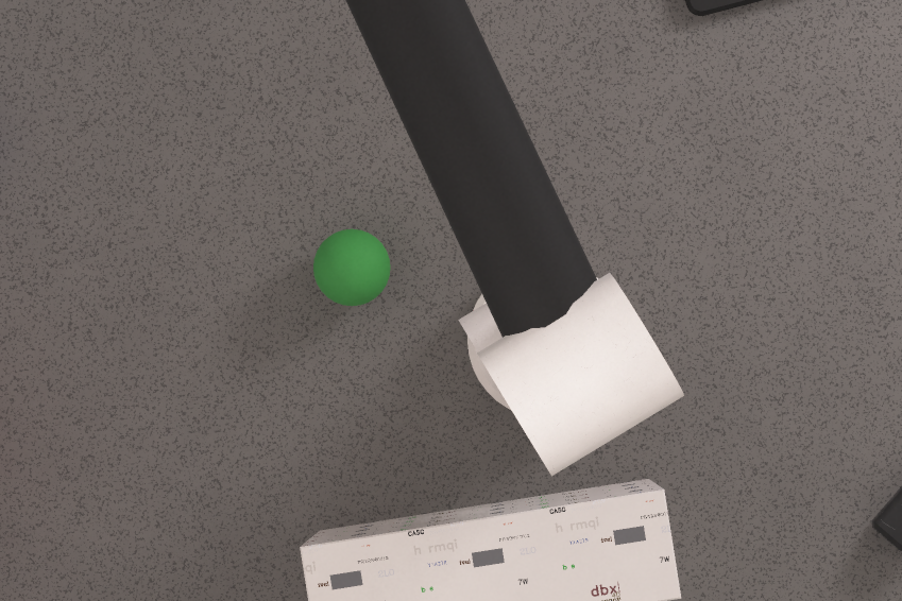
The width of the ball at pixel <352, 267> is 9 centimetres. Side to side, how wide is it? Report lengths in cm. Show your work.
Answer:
Actual size = 9.0 cm (given)
There's nothing to calculate: the width is 9.0 cm.
